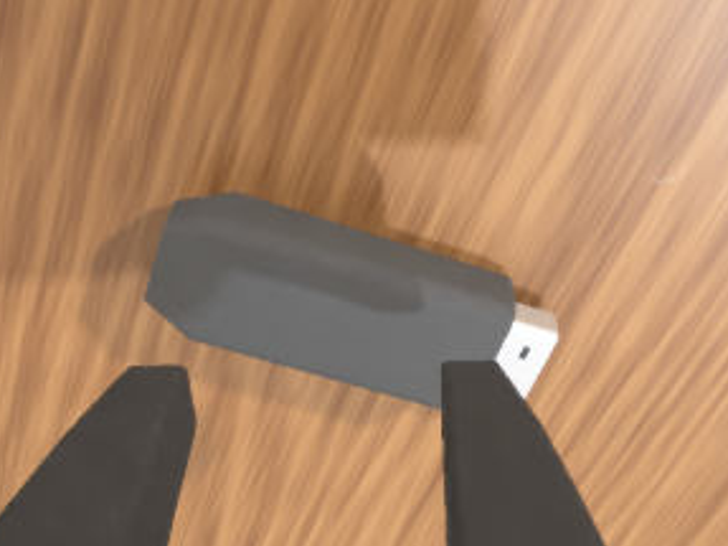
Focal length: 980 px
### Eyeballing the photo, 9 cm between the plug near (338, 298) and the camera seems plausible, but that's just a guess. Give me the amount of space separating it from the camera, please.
roughly 10.6 cm

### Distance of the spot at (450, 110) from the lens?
roughly 10.2 cm

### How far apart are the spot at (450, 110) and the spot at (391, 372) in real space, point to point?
roughly 3 cm

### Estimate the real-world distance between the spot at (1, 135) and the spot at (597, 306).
roughly 6.9 cm

